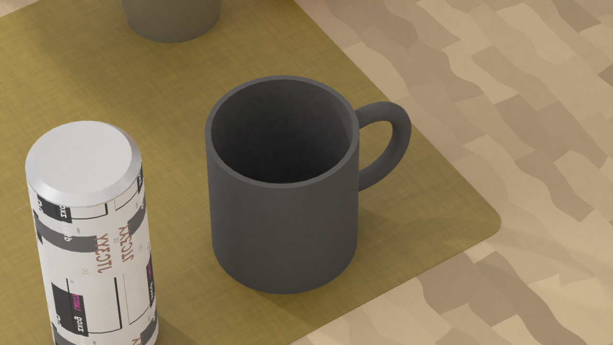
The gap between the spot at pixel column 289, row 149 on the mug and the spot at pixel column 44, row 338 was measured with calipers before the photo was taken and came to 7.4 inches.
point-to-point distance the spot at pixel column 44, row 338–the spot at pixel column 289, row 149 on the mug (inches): 7.4
